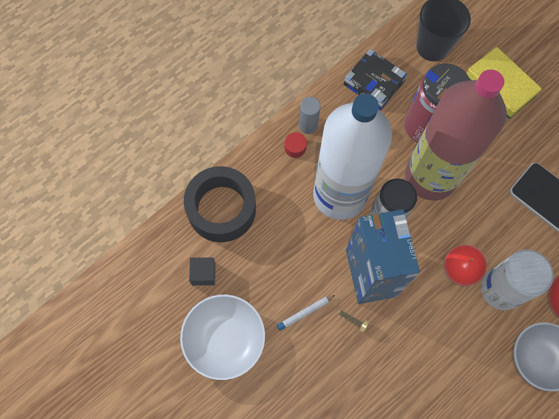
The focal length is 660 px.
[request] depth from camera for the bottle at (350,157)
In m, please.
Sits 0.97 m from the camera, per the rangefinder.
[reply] 0.97
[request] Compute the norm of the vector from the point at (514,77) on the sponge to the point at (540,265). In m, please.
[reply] 0.423
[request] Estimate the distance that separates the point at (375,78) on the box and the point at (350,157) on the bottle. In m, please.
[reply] 0.381
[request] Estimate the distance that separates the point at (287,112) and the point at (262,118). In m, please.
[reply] 0.982
